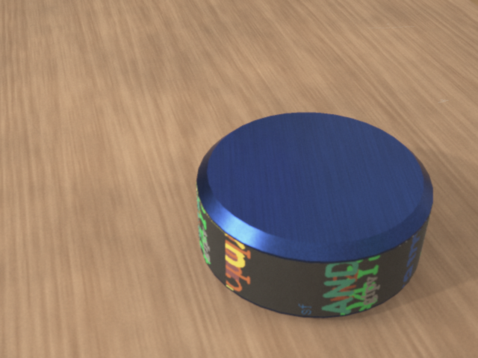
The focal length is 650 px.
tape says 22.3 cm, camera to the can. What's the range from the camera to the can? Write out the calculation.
Depth = 22.3 cm, as given
No estimate is needed, so the answer is 22.3 cm.
